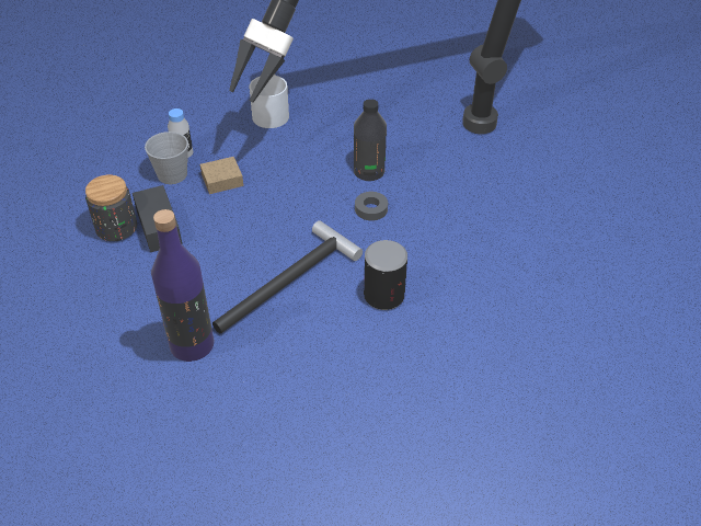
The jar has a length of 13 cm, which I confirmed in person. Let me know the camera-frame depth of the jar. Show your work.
Actual size = 13.0 cm, as given
Edge pixels: (101, 175), (120, 239)
Apparent size = √((120 − 101)² + (239 − 175)²) = 67 px
Focal length ≈ 830 px
Distance from the camera = focal length × actual size / apparent size = 830 × 13.0 / 67 = 161.0 cm
